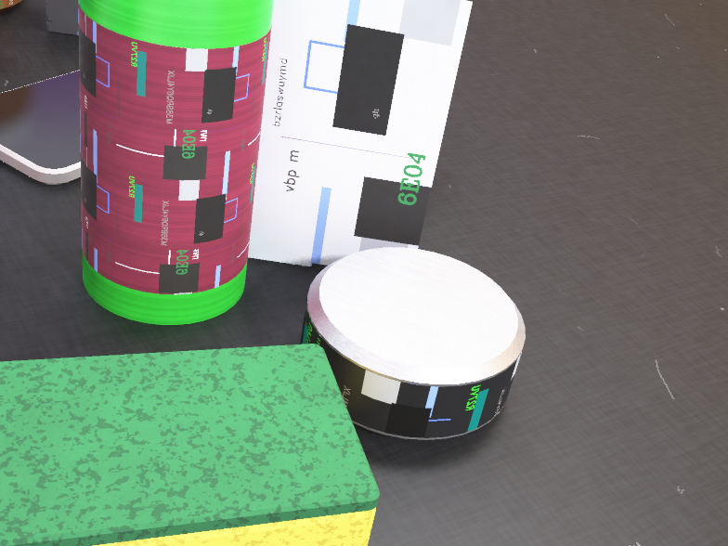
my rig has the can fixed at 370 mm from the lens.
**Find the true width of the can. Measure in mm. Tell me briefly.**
83 mm

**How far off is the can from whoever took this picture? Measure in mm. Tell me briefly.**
370 mm from the camera.

